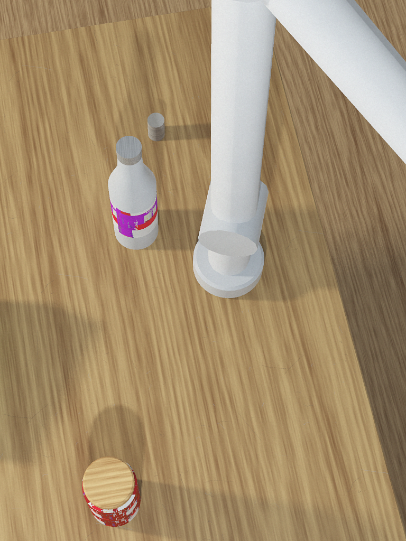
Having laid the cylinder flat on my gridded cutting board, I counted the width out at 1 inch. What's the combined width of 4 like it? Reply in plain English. That would be 4 inches.
